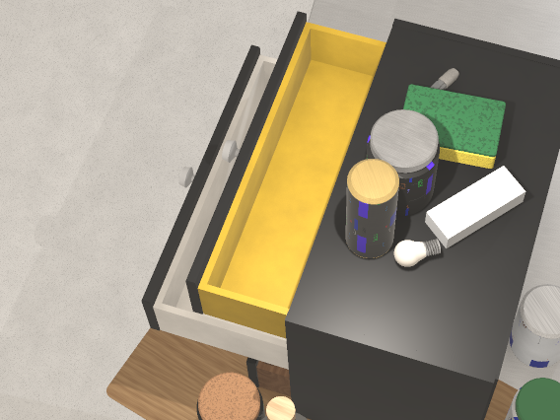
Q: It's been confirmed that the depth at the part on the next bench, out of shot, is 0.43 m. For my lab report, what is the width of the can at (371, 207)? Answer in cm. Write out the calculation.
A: Distance from the camera ~ 124.6 cm
Endpoints: (346, 207), (396, 209)
Size in the image = sqrt((396 - 346)**2 + (209 - 207)**2) = 50 px
Focal length ~ 1210 px
True size = distance from the camera * size in the image / focal length = 124.6 * 50 / 1210 = 5.1 cm
